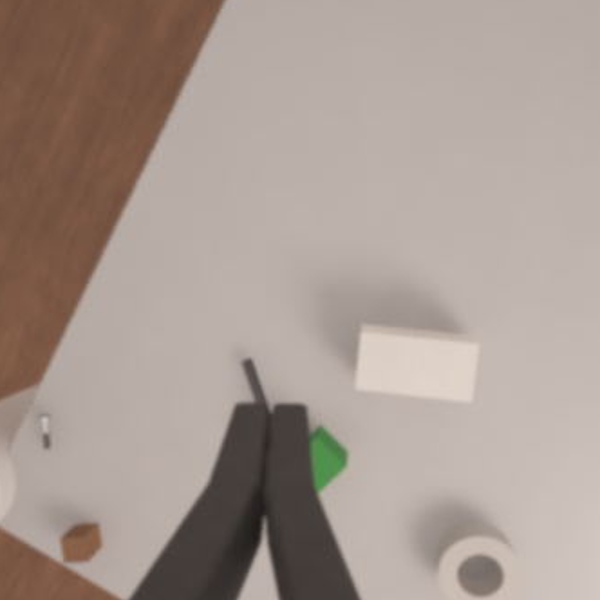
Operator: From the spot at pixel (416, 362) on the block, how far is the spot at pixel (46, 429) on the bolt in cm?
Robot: 28.2 centimeters
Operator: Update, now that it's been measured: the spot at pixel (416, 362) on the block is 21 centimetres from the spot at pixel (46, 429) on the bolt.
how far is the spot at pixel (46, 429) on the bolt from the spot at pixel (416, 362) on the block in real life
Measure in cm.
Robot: 21 centimeters
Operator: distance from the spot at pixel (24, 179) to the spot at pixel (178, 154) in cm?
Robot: 69.9 centimeters
